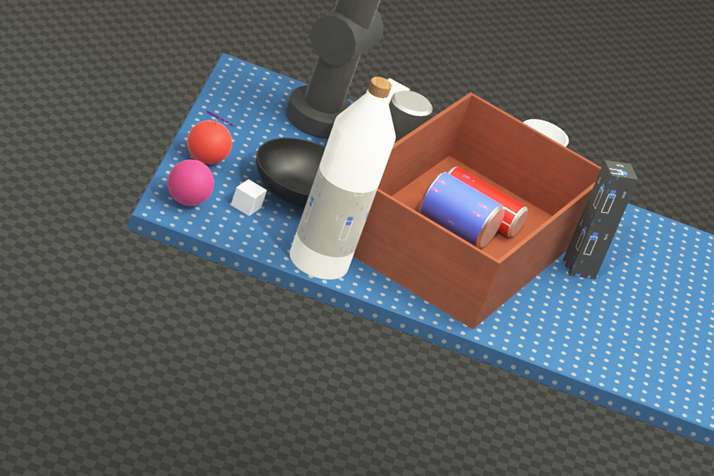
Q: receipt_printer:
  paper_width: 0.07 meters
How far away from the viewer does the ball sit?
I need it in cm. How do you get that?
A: Physical span ~ 6.5 cm
Edges: (168, 182), (213, 182)
Span in pixels = 213 - 168 = 45 px
Focal length ~ 2450 px
Distance from the camera = focal length * physical span / span in pixels = 2450 * 6.5 / 45 = 353.9 cm
